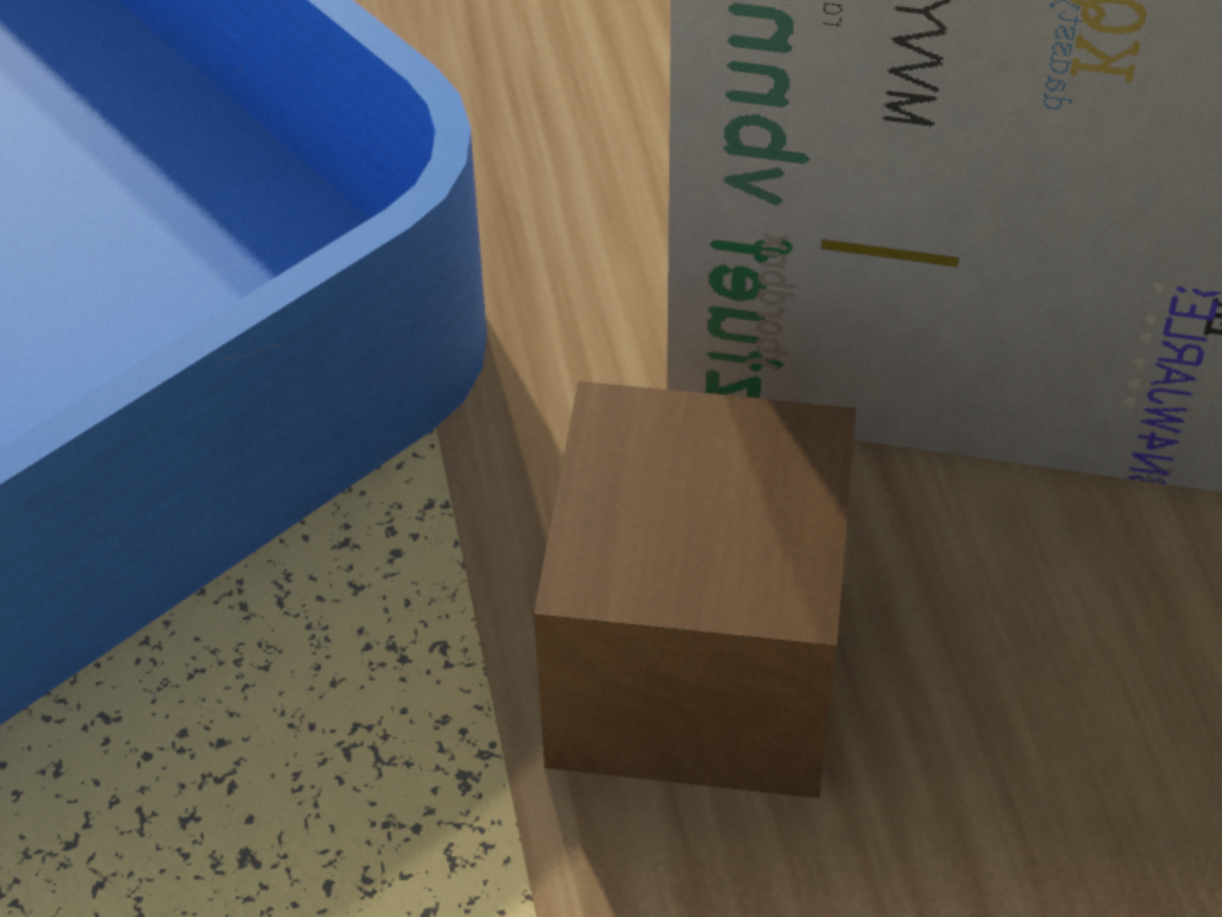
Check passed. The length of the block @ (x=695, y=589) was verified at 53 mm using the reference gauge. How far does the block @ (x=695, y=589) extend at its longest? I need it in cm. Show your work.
True size ≈ 5.3 cm (from the question)
There's nothing to calculate: the length is 5.3 cm.
